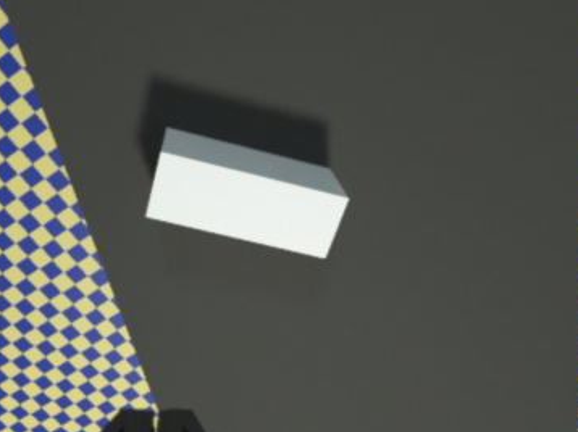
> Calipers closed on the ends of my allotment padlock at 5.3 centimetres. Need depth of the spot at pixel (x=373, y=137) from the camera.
24.7 centimetres.
